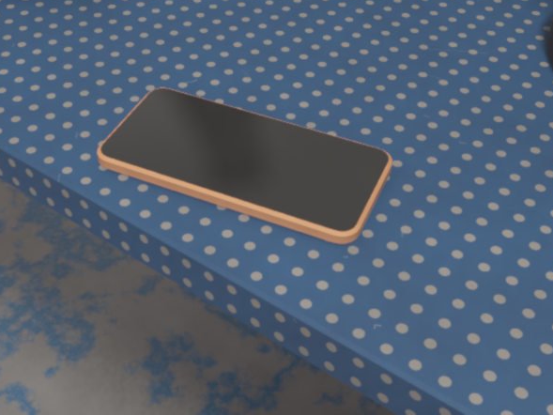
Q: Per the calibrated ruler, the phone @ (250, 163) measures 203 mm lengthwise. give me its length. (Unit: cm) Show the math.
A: Real size ≈ 20.3 cm (from the question)
Answer: 20.3 cm
